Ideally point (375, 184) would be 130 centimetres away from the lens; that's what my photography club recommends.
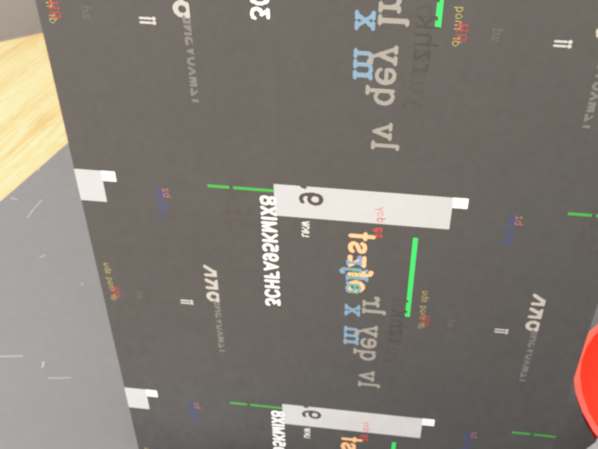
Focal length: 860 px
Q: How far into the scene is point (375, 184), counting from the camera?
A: about 30.1 centimetres
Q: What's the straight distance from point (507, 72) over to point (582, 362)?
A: about 22.2 centimetres
